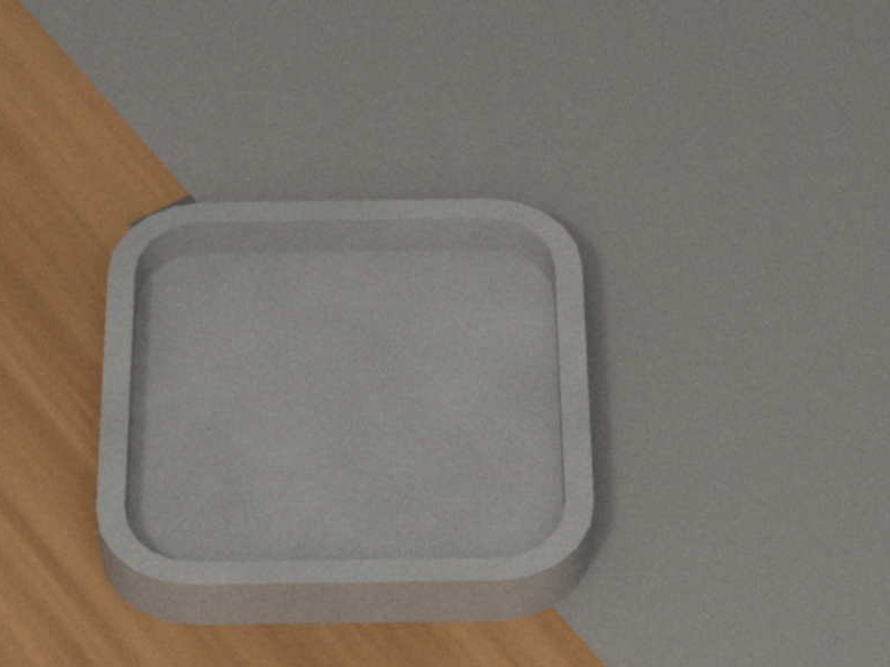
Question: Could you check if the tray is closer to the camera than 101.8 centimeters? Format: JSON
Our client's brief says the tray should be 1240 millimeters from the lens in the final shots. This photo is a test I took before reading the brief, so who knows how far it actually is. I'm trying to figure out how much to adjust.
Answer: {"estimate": true}

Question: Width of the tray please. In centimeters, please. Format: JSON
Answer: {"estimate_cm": 9.7}

